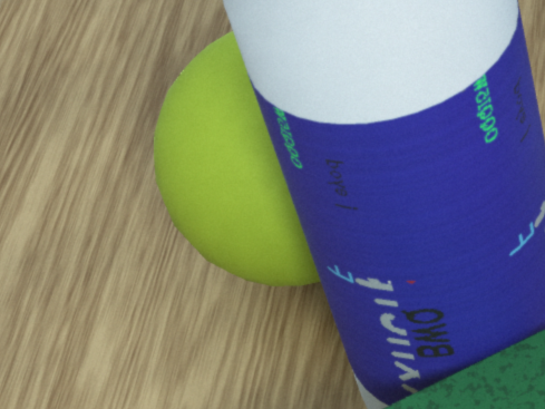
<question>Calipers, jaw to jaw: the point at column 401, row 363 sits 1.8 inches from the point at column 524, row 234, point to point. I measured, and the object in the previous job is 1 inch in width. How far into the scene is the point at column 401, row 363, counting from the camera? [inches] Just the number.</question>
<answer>15</answer>
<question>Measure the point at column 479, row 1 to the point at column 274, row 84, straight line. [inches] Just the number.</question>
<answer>1.8</answer>
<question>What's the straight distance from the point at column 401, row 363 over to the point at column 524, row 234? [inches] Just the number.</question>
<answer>1.8</answer>
